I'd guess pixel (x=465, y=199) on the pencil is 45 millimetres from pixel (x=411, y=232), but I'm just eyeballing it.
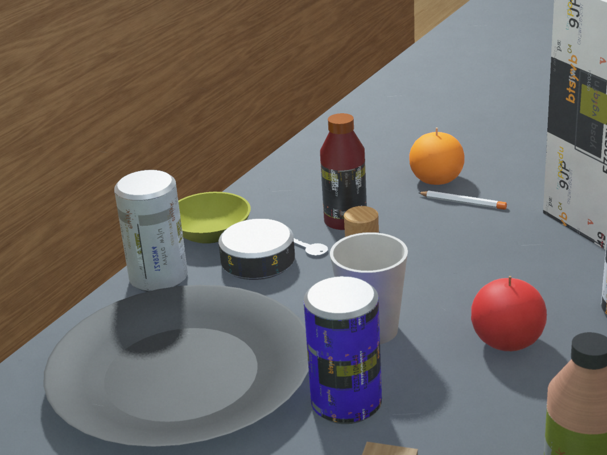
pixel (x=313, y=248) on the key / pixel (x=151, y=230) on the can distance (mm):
200
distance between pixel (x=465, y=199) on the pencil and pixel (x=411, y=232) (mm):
95
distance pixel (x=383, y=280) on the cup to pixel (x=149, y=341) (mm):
254
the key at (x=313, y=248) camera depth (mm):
1270
